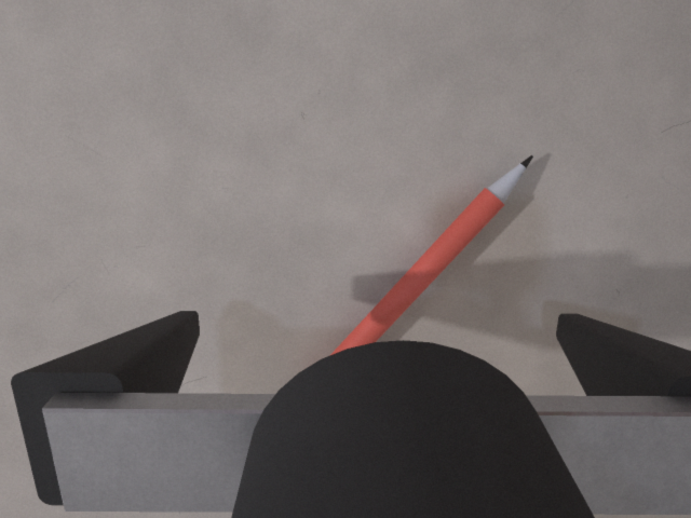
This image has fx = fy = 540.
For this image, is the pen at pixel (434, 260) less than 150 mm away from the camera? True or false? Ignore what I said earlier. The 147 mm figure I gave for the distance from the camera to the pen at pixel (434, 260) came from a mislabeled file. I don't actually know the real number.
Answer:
false
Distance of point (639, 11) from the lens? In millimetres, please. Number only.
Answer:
166
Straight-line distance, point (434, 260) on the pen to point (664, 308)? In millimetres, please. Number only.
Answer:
92
